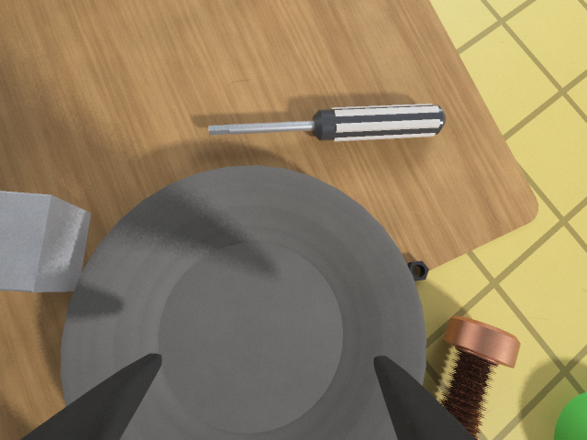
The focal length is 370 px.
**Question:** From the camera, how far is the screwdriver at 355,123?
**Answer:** About 7.4 inches.

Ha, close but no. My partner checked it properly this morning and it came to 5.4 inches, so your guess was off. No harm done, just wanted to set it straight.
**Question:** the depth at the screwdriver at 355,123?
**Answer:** 5.4 inches.

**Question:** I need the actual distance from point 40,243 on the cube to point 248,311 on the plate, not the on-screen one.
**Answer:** About 2.6 inches.

